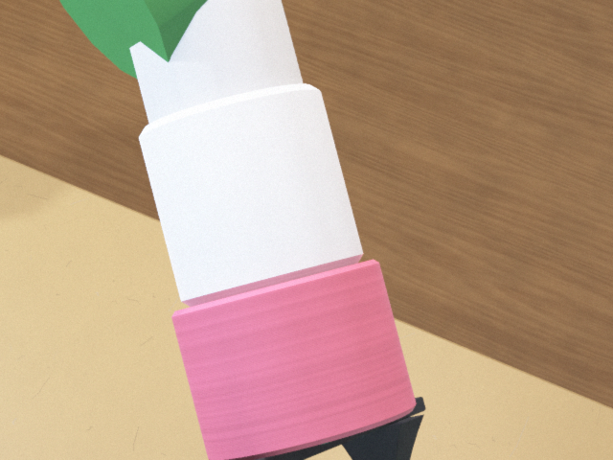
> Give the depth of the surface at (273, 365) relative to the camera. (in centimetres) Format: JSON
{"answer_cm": 56}
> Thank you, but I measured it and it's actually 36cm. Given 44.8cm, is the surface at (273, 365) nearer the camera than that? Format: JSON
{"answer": true}
